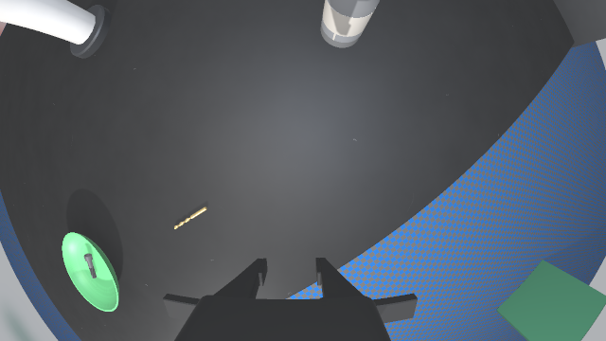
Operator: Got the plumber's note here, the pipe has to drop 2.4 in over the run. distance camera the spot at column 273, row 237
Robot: Its depth is about 10.4 in.
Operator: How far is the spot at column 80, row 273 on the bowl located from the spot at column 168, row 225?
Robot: roughly 9.9 in
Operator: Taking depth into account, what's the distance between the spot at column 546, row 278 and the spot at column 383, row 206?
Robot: About 95.2 in apart.
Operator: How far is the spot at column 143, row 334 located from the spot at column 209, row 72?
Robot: Looks like 17.8 in.
